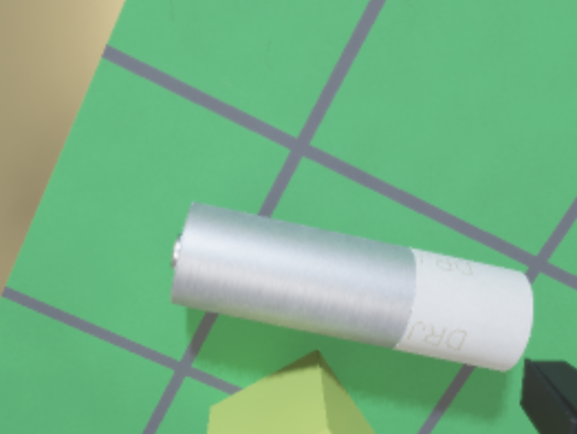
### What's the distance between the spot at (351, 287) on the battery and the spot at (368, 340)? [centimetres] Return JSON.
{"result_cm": 1.3}

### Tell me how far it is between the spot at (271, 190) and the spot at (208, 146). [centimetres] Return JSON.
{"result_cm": 1.6}

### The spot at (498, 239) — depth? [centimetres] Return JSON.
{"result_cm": 15.2}

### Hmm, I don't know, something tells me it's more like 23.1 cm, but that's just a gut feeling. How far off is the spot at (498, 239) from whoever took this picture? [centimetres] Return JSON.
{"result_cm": 15.2}

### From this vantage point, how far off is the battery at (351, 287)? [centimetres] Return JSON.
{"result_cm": 13.3}

